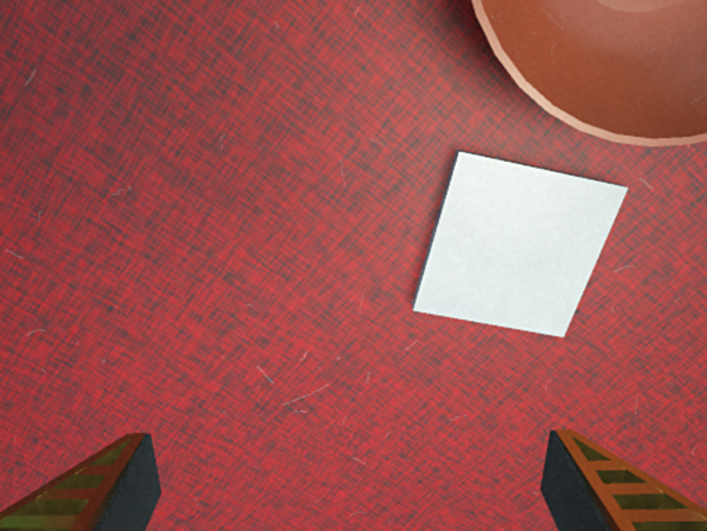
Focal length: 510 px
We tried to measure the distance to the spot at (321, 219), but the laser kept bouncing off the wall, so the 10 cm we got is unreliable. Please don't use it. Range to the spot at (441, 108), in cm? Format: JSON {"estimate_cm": 23.5}
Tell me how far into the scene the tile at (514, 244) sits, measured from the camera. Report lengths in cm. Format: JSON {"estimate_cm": 25.6}
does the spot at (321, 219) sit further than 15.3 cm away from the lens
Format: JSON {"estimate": true}
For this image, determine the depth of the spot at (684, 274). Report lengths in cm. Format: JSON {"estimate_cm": 27.2}
